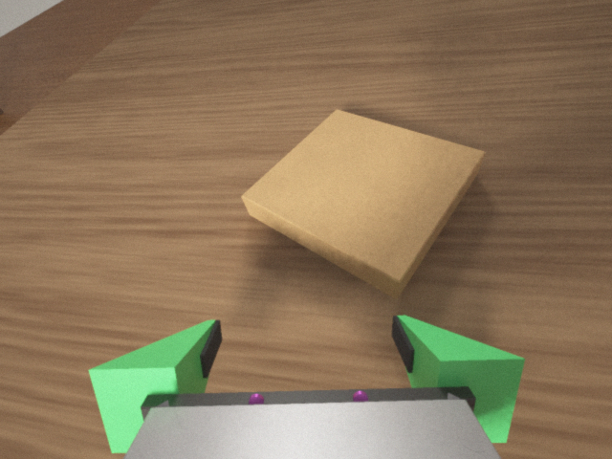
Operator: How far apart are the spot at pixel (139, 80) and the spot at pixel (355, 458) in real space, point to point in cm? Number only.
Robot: 47.7
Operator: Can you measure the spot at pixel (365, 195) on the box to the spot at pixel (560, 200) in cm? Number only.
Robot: 12.4
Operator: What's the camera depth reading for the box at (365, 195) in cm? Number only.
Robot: 19.5
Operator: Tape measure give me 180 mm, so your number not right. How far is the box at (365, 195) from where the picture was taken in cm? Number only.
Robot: 18
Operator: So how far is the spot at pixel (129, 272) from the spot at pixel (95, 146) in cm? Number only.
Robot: 17.3
